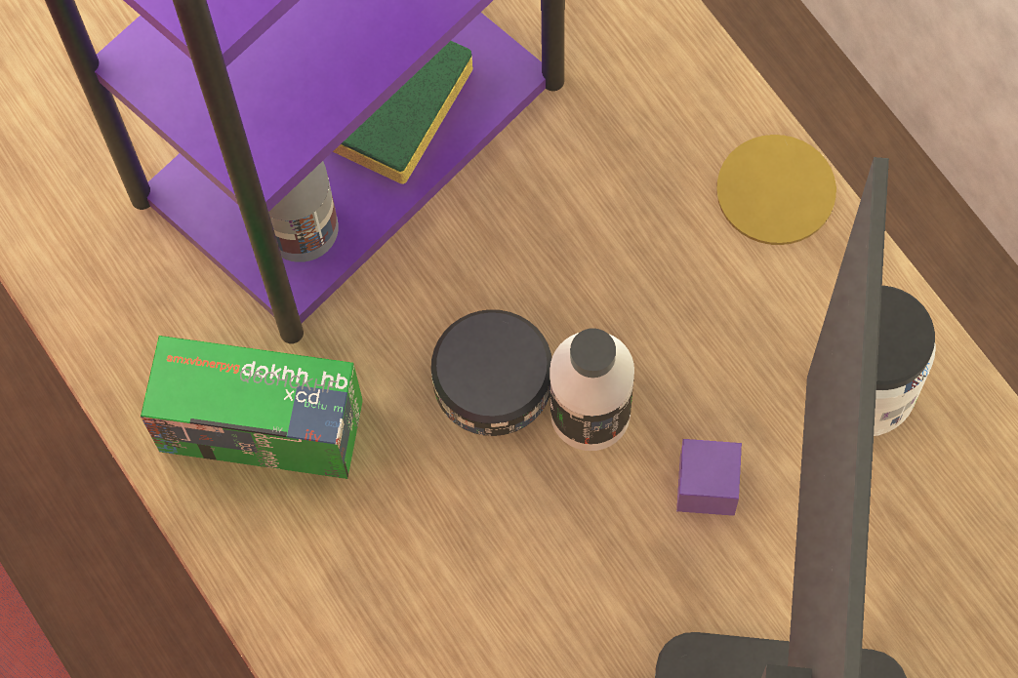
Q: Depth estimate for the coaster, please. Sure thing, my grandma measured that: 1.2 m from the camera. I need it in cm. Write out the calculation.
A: Depth: about 120.0 cm (from the question)
Answer: 120.0 cm
